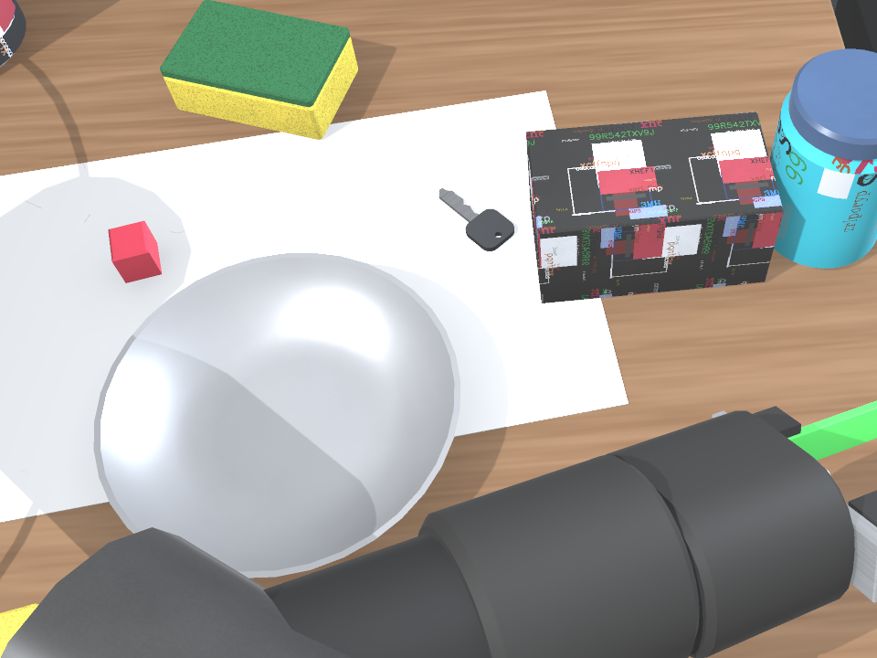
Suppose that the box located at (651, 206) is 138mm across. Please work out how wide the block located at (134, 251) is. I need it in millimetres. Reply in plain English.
27mm wide.
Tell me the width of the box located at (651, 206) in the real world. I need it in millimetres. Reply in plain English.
No need to estimate: it's 138mm.
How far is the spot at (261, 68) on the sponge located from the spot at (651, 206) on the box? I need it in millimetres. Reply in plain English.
It comes to 283mm.
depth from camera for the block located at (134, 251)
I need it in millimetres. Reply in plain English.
638mm from the camera.
